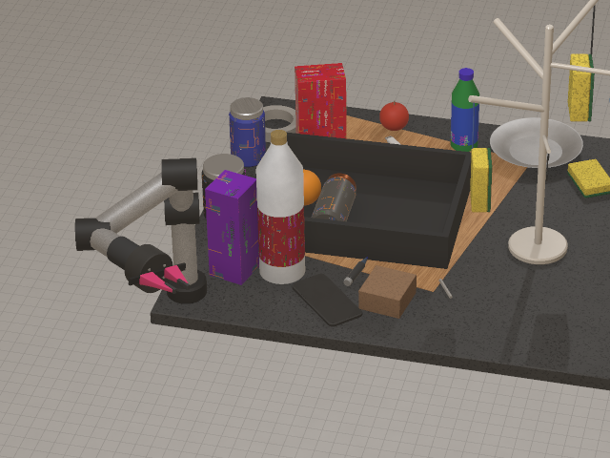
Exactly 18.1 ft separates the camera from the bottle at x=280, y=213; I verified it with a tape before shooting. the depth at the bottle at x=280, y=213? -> 18.1 ft
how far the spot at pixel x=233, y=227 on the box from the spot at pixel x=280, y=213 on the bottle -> 0.4 ft
